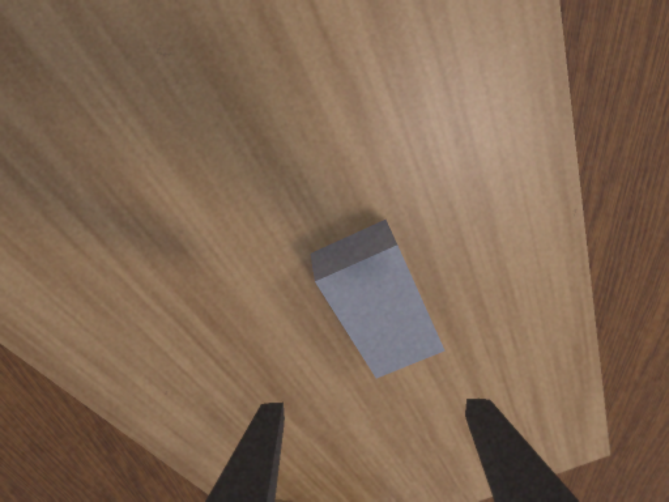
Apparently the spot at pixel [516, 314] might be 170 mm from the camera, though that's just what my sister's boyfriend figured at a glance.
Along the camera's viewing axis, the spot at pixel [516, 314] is 199 mm out.
